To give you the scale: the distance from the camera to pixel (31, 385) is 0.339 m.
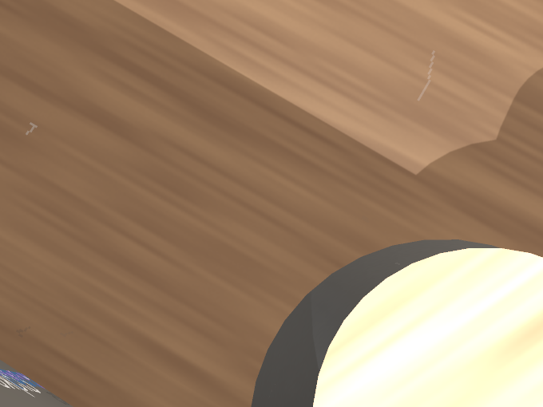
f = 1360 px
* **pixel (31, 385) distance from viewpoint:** 0.339 m
